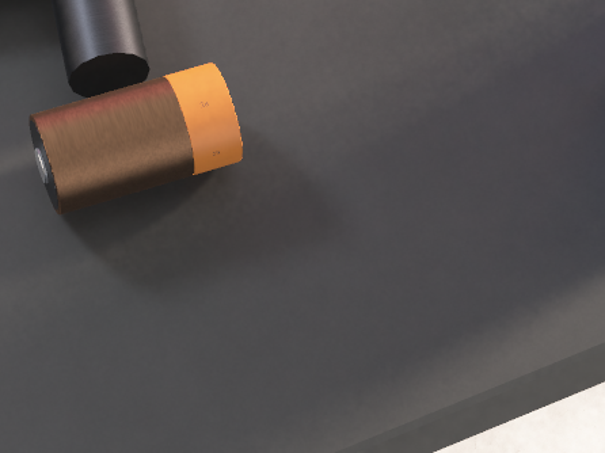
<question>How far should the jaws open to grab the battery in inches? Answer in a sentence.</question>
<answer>The width across the battery works out to 1.3 inches.</answer>
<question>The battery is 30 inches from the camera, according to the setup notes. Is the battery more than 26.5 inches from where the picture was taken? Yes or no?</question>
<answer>Yes</answer>
